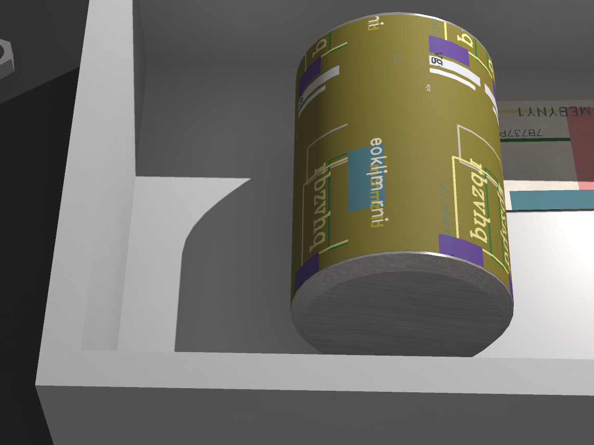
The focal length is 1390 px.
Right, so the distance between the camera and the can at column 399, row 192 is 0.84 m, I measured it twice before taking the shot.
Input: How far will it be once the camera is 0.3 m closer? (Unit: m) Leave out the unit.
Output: 0.54
